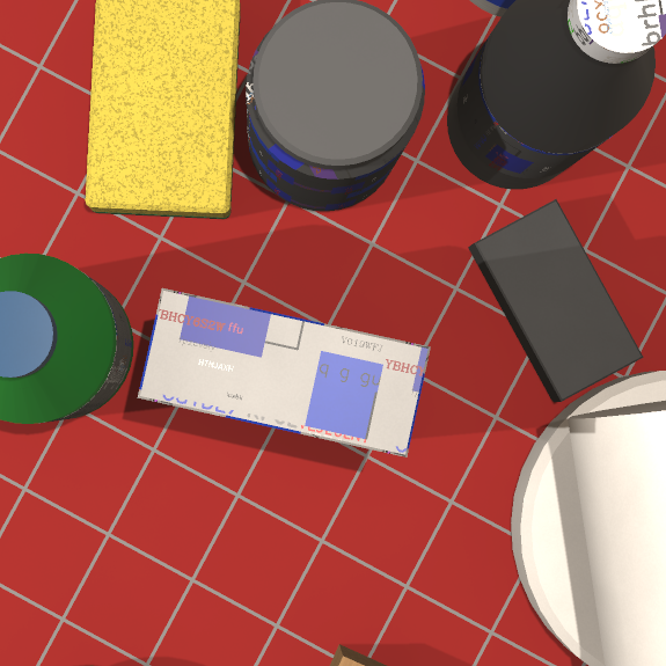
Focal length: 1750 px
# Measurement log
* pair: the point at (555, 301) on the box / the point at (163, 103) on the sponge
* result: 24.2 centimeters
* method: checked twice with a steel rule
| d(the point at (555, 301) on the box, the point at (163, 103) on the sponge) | 24.2 centimeters |
